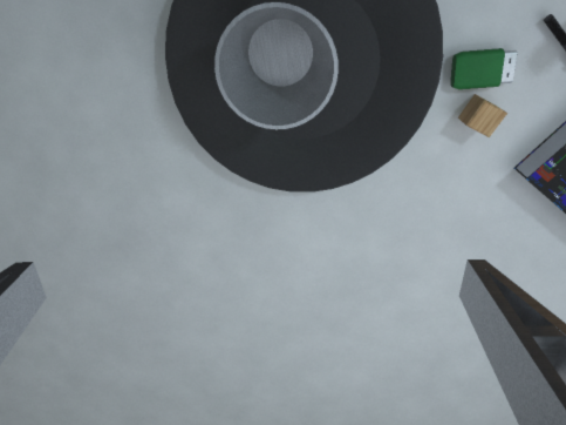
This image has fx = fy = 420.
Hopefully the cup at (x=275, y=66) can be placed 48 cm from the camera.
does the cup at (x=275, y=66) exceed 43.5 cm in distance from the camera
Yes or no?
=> No.
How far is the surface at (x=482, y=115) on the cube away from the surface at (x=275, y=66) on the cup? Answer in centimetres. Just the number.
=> 18.9
